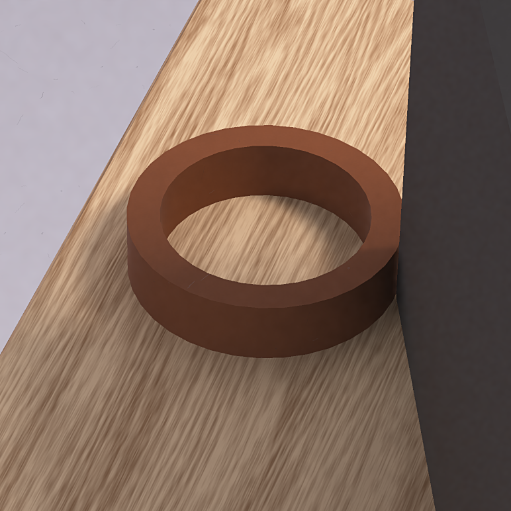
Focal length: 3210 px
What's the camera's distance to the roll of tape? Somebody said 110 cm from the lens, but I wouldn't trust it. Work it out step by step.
Real span ≈ 9.6 cm
Endpoints: (127, 241), (398, 241)
Apparent span = 398 − 127 = 271 px
Distance from the camera = focal length × real span / apparent span = 3210 × 9.6 / 271 = 113.7 cm
